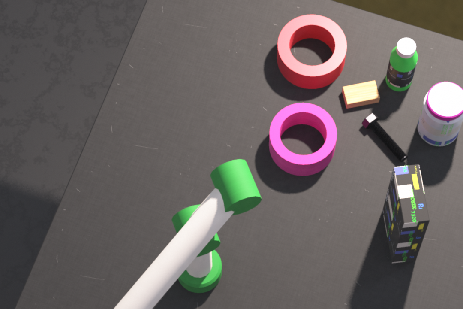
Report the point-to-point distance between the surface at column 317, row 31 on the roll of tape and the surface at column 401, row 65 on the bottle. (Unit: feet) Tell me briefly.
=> Close to 0.6 feet.
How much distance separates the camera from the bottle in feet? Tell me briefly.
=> 7.6 feet.
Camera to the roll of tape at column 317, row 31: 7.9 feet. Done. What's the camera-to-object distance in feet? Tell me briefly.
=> From what you told me, 7.9 feet.
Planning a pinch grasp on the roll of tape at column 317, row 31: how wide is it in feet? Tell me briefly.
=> 0.4 feet wide.
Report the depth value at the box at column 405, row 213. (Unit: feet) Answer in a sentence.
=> It's 6.9 feet away.
